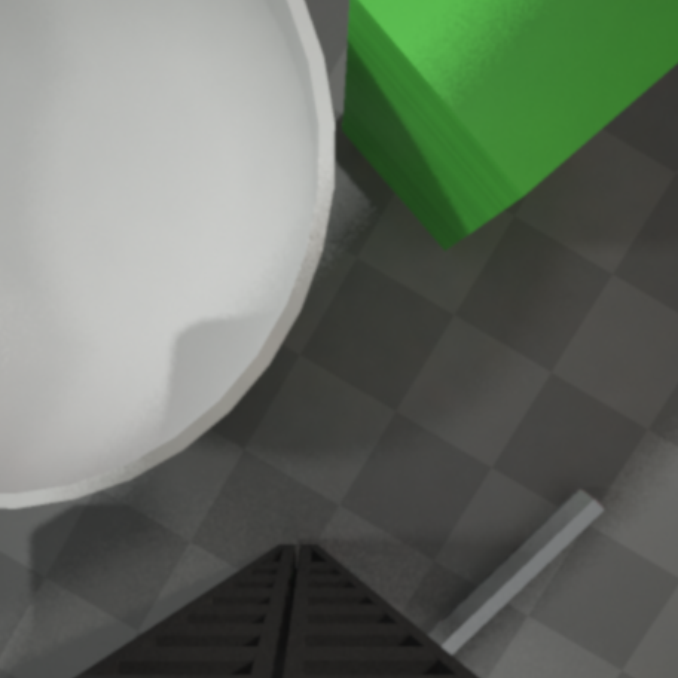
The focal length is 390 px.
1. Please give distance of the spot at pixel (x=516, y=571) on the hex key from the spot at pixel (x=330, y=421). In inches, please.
2.7
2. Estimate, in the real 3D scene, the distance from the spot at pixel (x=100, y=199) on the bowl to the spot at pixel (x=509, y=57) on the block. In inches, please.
4.2
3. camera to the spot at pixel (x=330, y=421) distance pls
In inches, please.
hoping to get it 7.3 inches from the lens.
4.6
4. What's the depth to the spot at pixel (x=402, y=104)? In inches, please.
3.2
